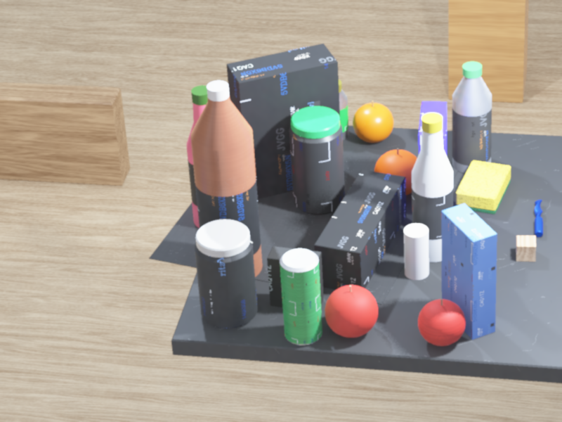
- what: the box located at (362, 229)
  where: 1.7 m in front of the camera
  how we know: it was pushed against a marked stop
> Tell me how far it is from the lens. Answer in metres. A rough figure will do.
1.7 m
